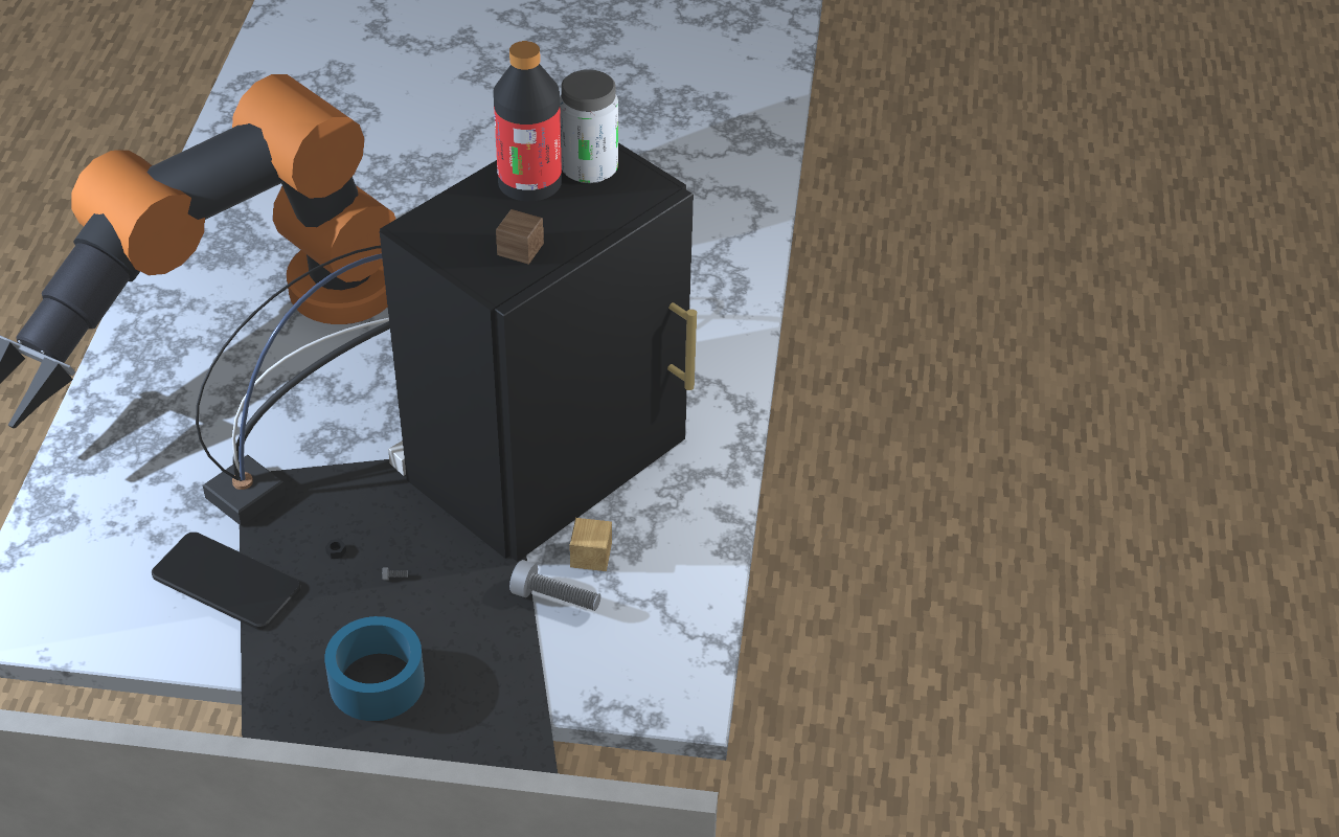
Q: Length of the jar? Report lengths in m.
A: 0.12 m.
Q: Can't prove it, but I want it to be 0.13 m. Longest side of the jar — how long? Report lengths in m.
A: 0.12 m.
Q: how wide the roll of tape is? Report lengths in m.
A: 0.1 m.
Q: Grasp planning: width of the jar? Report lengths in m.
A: 0.06 m.
